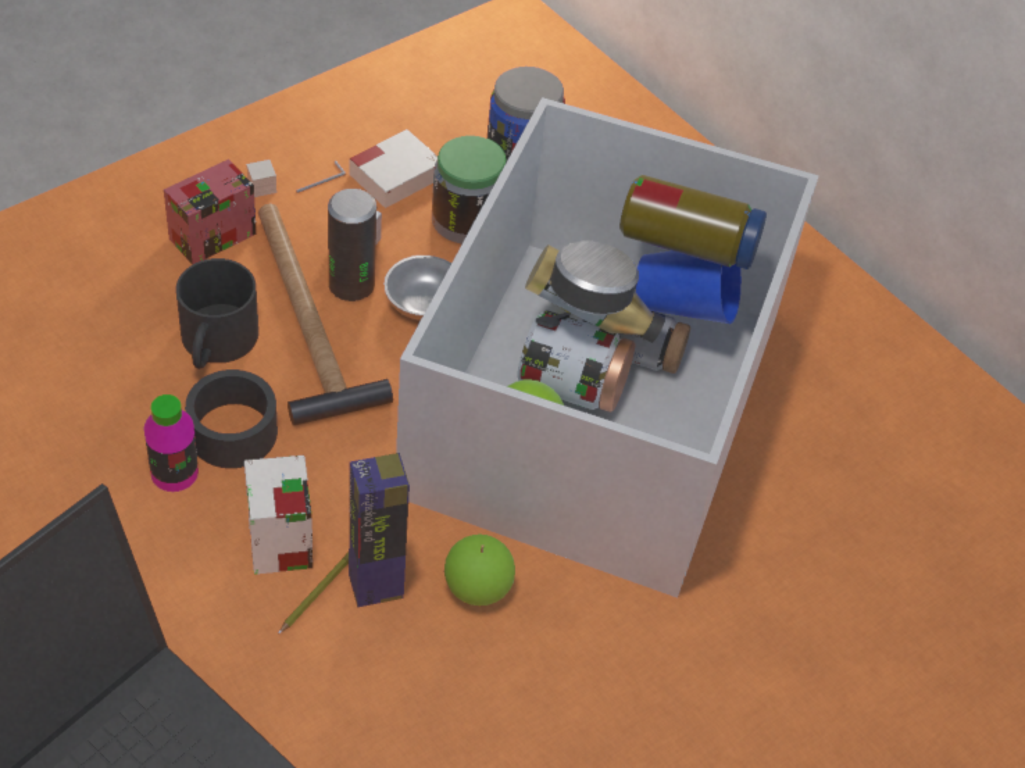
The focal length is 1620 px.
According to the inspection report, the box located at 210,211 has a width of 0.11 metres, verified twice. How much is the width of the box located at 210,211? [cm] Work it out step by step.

Actual span = 11.0 cm, as given
There's nothing to calculate: the width is 11.0 cm.
